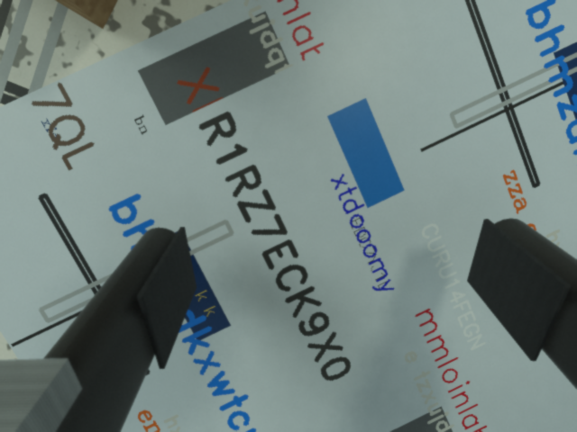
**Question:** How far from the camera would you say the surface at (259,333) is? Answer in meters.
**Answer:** 0.1

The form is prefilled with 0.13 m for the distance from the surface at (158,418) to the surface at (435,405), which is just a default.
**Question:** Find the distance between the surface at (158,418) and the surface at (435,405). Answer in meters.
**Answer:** 0.09

